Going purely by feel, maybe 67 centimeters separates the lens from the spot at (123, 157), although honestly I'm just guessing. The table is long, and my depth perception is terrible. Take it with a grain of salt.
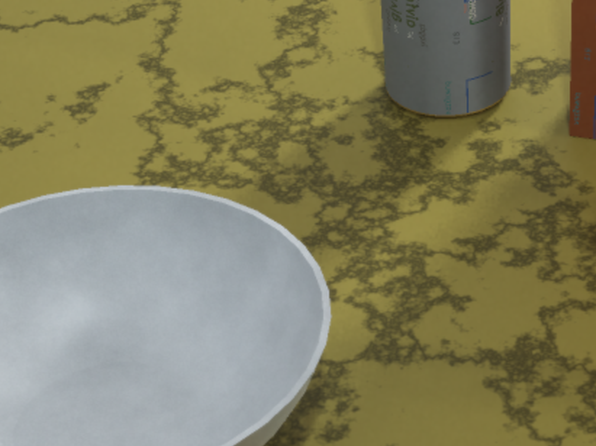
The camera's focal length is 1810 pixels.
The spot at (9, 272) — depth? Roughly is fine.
80 centimeters
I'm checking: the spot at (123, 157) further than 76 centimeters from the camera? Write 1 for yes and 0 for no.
1
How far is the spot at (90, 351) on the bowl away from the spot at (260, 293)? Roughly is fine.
8 centimeters
